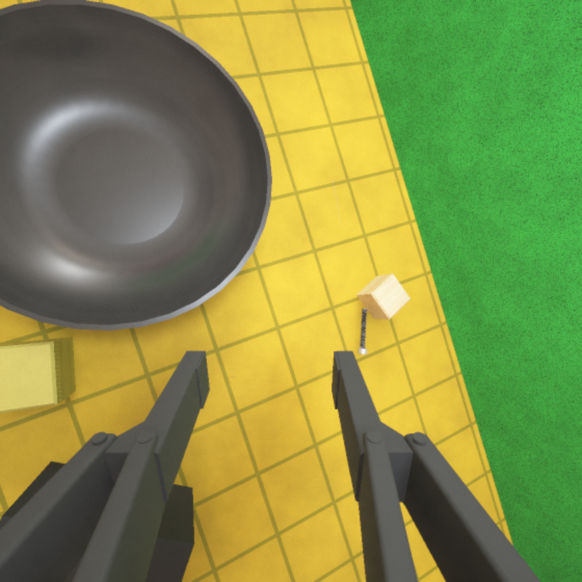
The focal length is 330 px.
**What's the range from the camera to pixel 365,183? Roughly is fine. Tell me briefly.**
It's roughly 28 centimeters from the lens.

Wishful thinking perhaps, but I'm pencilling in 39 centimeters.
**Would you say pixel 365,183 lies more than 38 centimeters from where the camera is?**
No

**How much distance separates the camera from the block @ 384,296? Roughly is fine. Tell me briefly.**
25 centimeters or so.

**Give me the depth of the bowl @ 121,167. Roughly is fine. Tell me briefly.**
Roughly 22 centimeters from the viewpoint.

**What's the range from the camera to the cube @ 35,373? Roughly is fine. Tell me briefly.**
About 18 centimeters from the camera.

